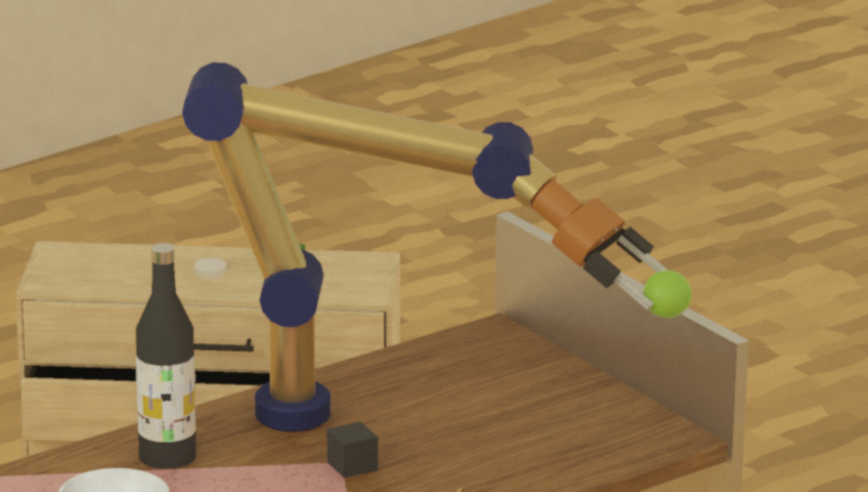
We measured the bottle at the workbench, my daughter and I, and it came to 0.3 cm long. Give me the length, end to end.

That 0.3 cm doesn't fit this picture. I'd estimate 0.3 metres.

